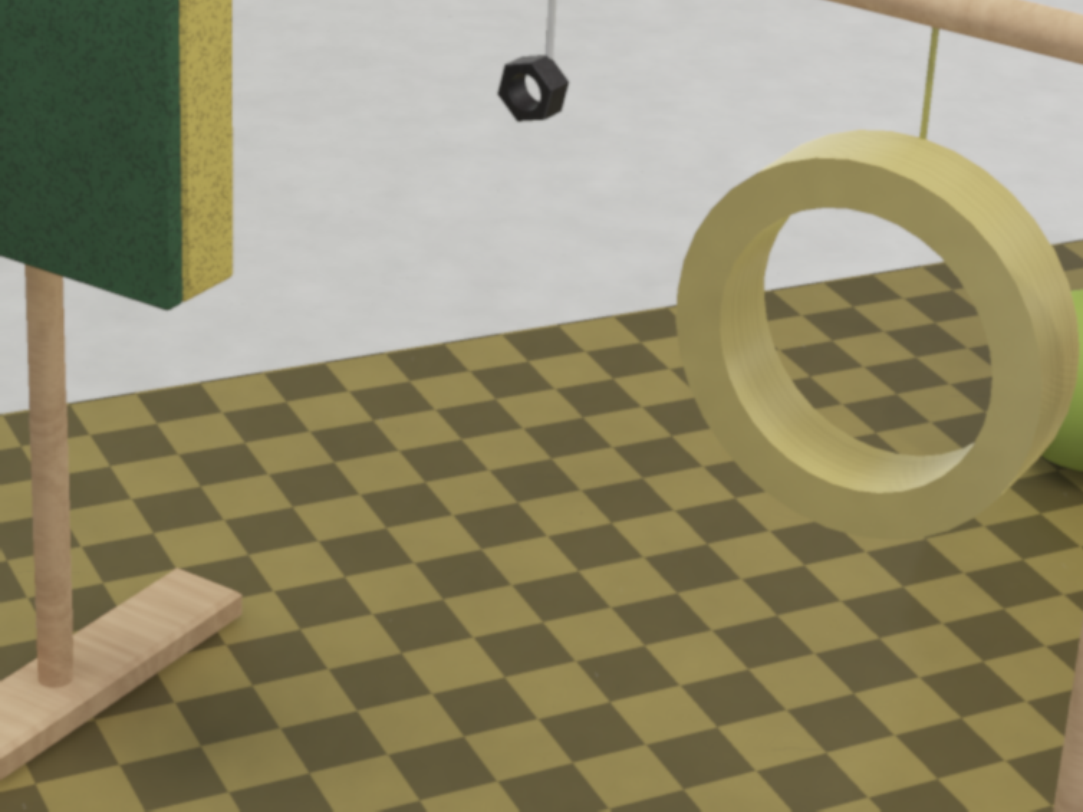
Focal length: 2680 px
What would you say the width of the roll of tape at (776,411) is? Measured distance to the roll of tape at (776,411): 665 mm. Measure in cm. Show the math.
Distance from the camera ≈ 66.5 cm (your figure)
Edges: (733, 187), (1020, 475)
Apparent size = sqrt((1020 - 733)^2 + (475 - 187)^2) = 407 px
Actual size = distance from the camera * apparent size / focal length = 66.5 * 407 / 2680 = 10.1 cm
